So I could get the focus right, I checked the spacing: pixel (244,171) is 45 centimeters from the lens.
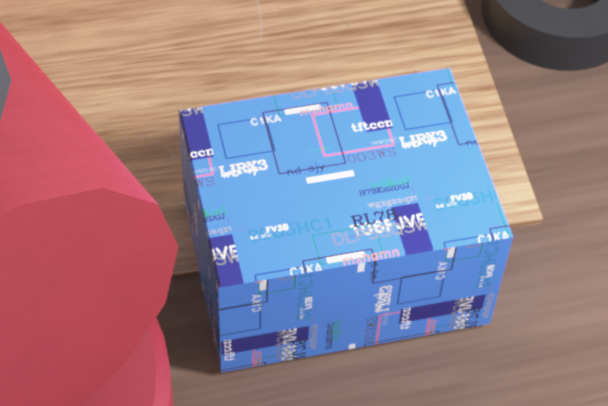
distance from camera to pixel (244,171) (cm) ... 45
